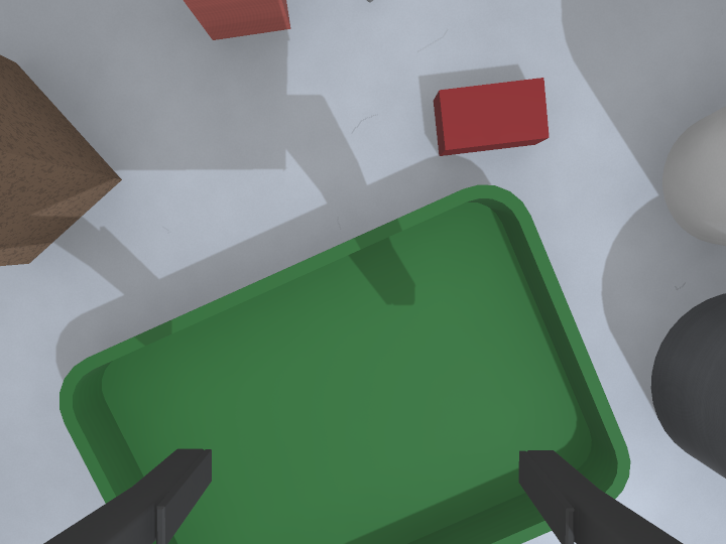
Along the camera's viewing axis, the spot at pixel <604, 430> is 210 millimetres out.
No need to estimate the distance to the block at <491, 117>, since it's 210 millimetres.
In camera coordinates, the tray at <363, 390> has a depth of 233 millimetres.
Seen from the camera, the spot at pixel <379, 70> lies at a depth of 224 millimetres.
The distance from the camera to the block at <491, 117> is 210 millimetres.
